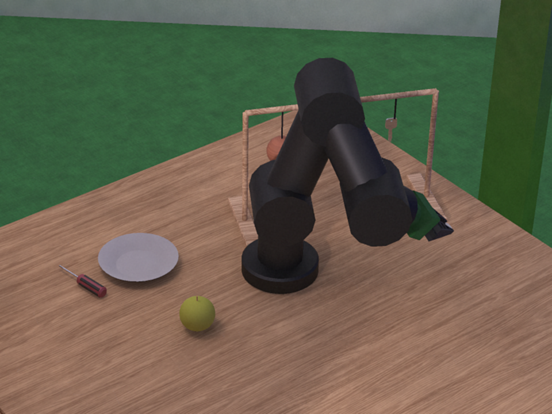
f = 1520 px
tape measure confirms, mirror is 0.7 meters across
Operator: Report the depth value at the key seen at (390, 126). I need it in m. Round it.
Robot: Its depth is about 2.9 meters.
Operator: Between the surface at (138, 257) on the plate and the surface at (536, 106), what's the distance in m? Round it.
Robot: ~1.4 meters
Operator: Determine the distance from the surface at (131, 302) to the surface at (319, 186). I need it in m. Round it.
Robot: Roughly 0.5 meters in a straight line.
